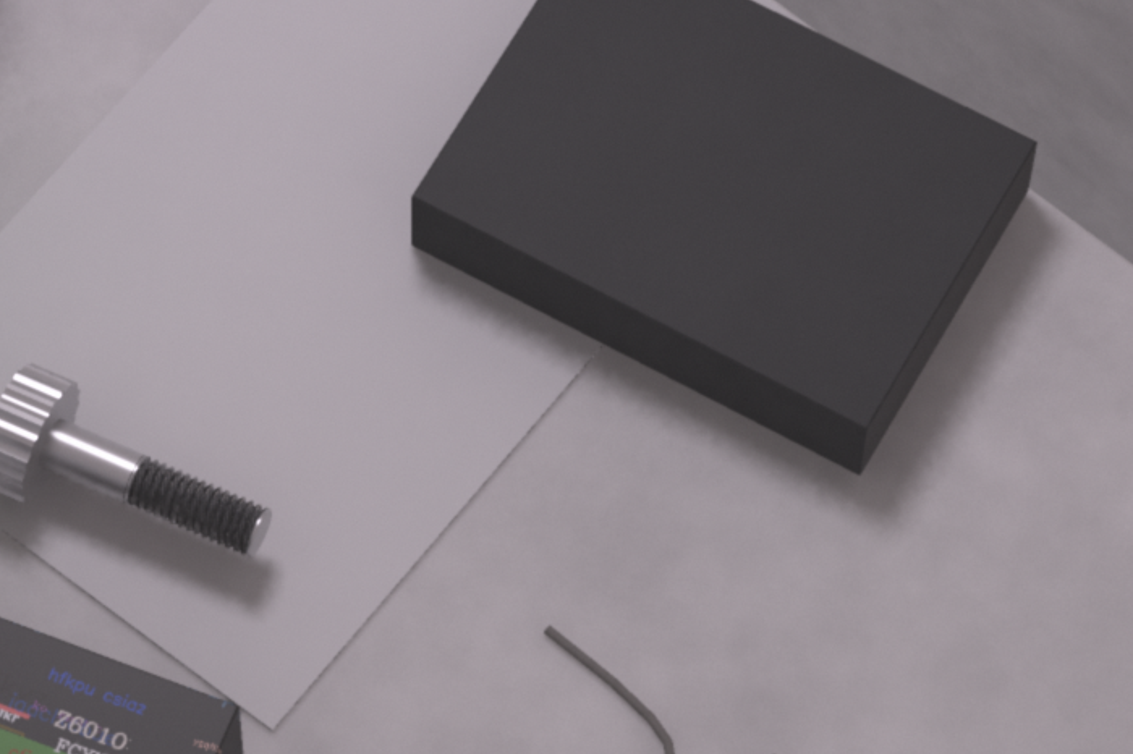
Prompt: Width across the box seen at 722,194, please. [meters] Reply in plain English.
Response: 0.2 metres wide.

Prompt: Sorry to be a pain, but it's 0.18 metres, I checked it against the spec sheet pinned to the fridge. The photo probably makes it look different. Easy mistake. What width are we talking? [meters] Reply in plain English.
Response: 0.18 metres

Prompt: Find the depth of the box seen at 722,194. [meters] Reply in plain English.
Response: The camera is 2.12 metres from the box seen at 722,194.

